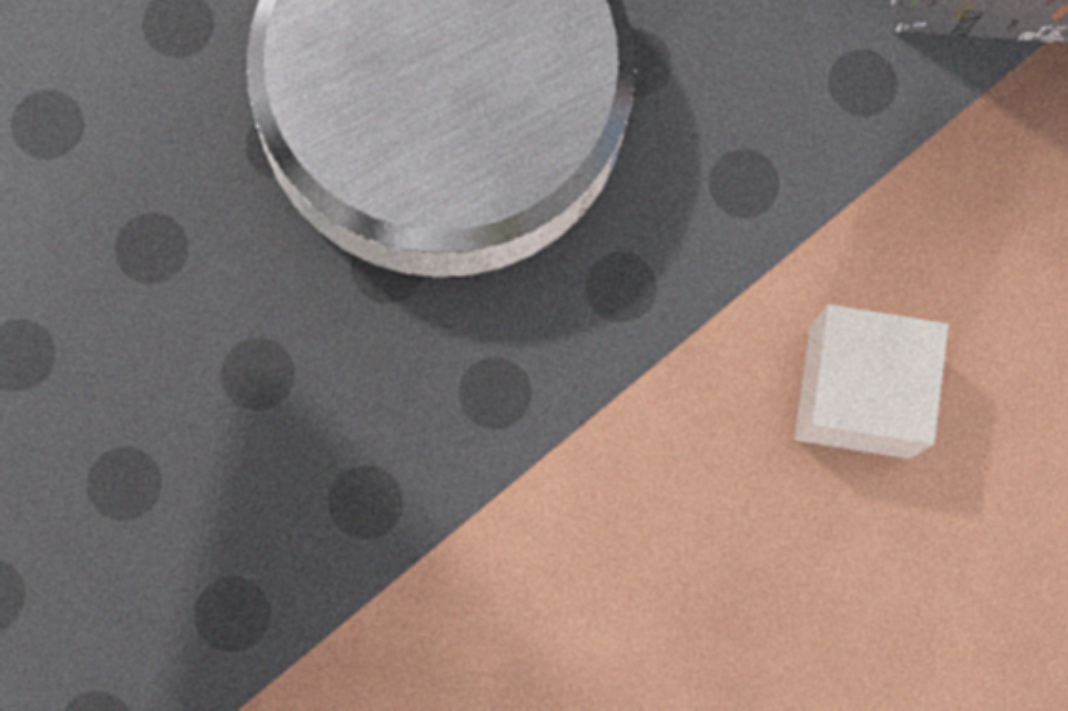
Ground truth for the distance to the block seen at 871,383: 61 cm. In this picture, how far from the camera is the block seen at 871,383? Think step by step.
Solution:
Distance ≈ 61.0 cm (your figure)
Answer: 61.0 cm
